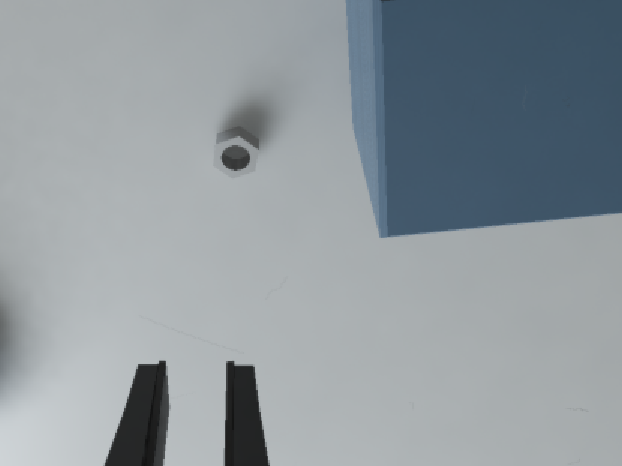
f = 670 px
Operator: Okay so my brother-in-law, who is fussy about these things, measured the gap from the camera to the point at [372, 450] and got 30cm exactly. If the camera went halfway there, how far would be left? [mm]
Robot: 150 mm
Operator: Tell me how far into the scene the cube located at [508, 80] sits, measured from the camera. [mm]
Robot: 134 mm
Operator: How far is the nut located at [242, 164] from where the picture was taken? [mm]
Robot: 203 mm
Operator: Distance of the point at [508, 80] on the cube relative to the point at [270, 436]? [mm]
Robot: 204 mm
